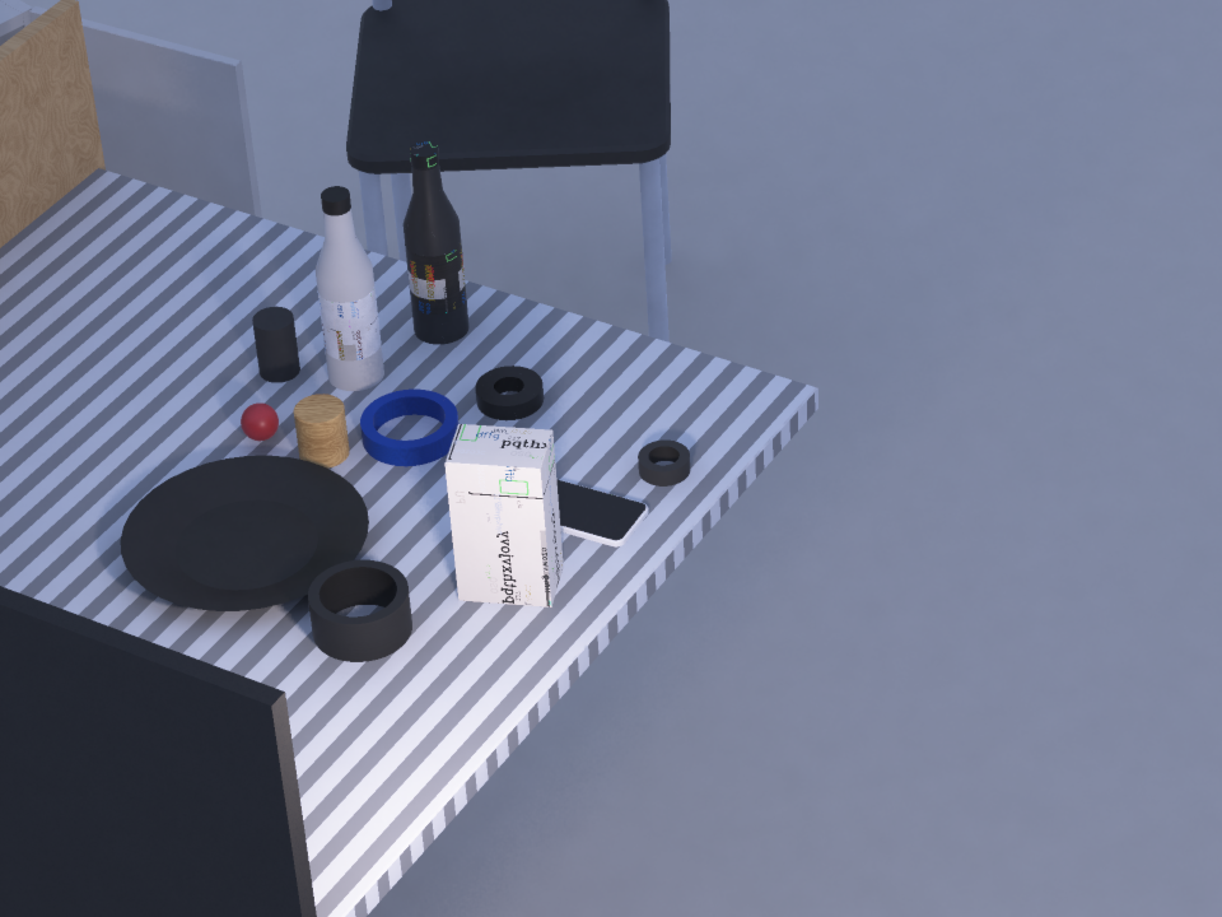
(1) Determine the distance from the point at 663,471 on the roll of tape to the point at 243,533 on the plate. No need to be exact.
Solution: About 43 centimeters.
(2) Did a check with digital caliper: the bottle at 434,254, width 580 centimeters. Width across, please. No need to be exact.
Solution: That 580 centimeters doesn't fit this picture. I'd estimate 6 centimeters.
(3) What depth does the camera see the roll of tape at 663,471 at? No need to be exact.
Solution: About 381 centimeters.
